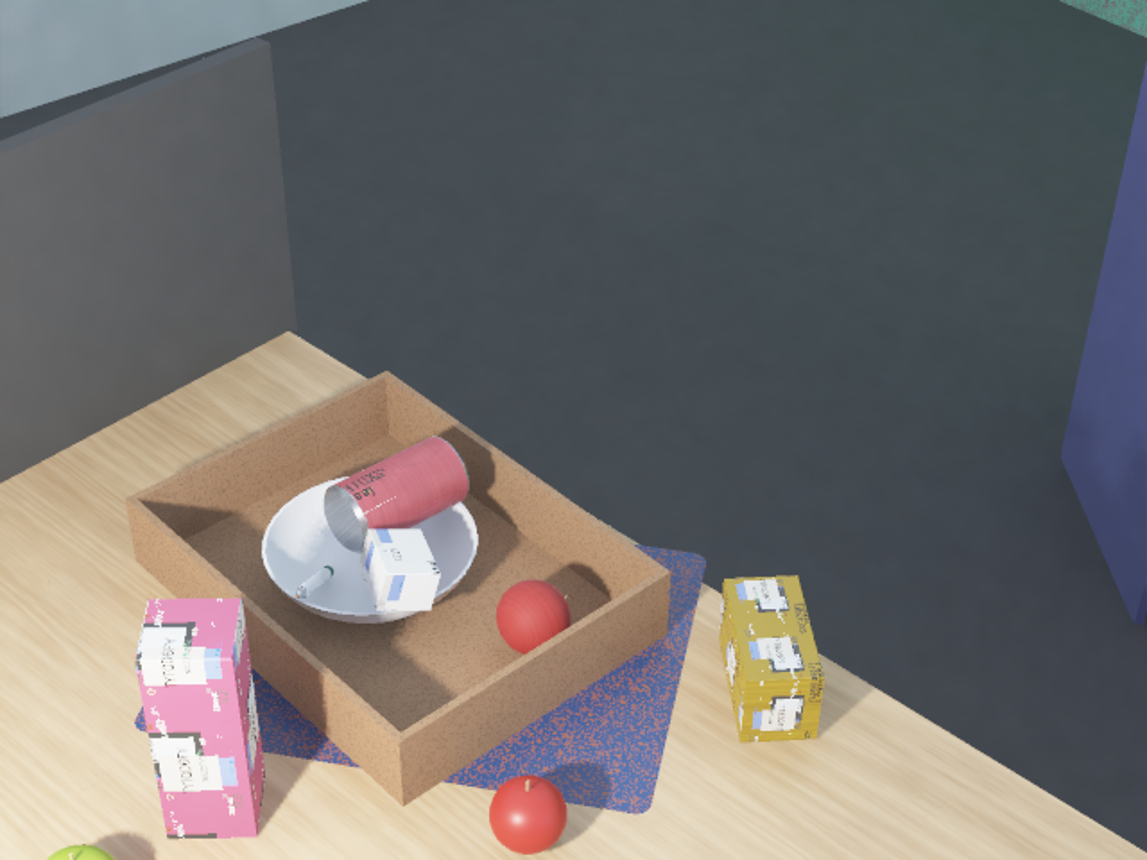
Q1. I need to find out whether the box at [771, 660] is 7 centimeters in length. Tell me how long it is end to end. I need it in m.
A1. about 0.14 metres

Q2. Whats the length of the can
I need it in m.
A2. about 0.13 metres

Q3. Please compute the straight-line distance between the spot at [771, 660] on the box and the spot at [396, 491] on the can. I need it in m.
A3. about 0.37 metres

